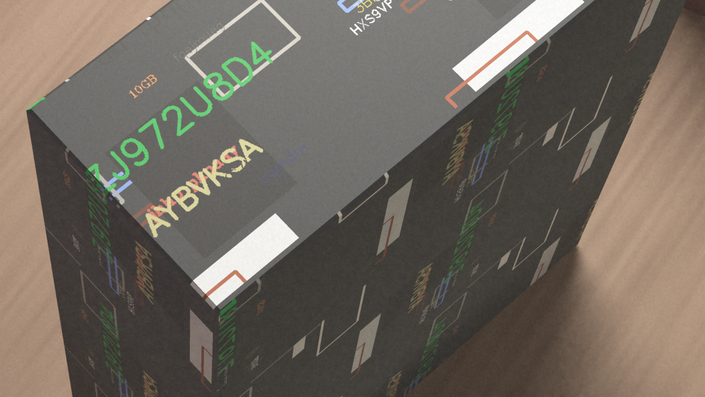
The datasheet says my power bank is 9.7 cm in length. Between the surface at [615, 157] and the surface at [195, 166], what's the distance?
Close to 20.3 cm.
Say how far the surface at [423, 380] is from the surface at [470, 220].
Straight line: 13.1 cm.
